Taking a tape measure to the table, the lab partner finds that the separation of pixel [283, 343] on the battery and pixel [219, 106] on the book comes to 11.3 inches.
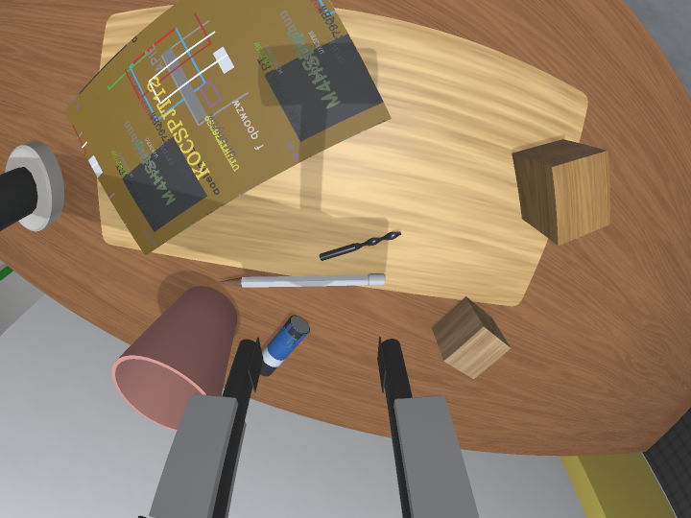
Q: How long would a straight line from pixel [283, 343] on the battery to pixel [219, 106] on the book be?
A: 11.3 inches
